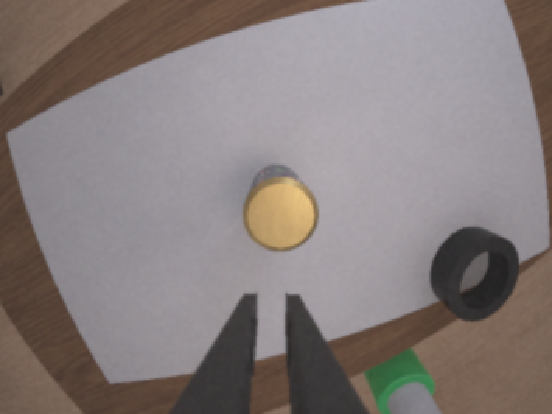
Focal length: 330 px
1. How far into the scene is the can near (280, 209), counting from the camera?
226 millimeters
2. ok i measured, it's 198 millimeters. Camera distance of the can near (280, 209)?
198 millimeters
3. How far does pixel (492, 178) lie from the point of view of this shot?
317 millimeters
